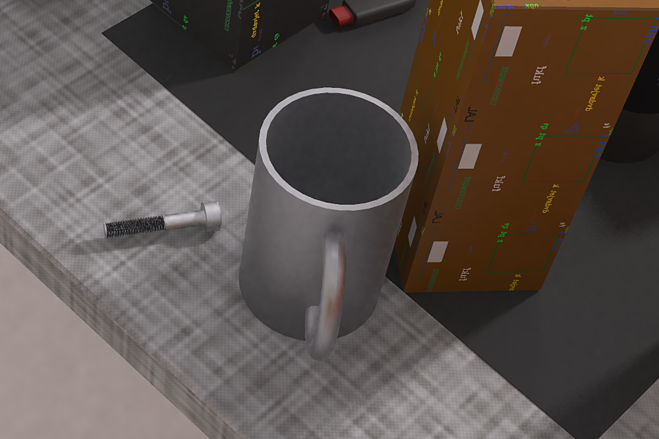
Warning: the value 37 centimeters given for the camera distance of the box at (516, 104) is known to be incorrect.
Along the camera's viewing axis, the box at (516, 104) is 57 centimeters out.
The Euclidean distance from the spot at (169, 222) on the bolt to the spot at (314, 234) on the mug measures 11 centimeters.
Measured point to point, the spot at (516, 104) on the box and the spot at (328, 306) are 11 centimeters apart.
